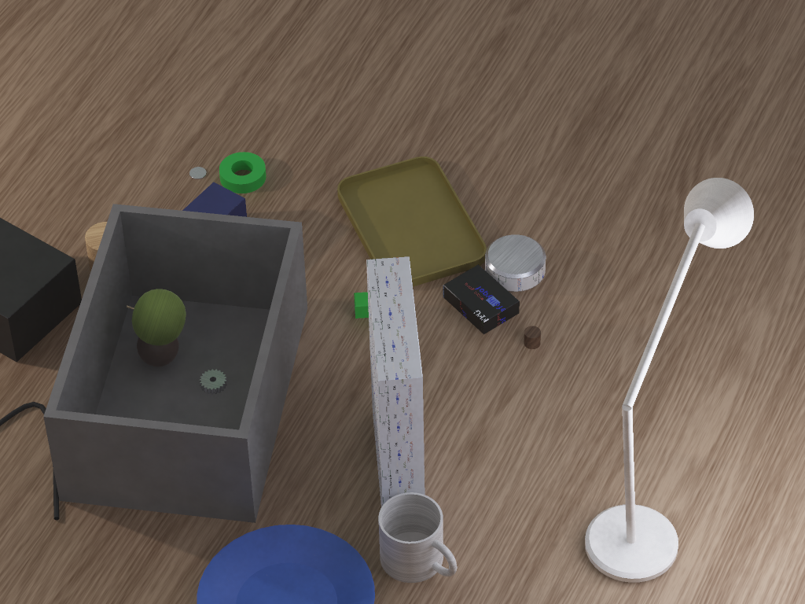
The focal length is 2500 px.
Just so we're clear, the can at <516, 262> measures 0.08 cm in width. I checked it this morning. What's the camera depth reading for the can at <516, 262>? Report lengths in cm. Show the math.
0.08 cm can't be right, so I'll go by the picture.
Physical size ≈ 8.3 cm
Edge pixels: (485, 263), (545, 263)
Size in pixels = 545 − 485 = 60 px
Depth = focal length × physical size / size in pixels = 2500 × 8.3 / 60 = 345.8 cm
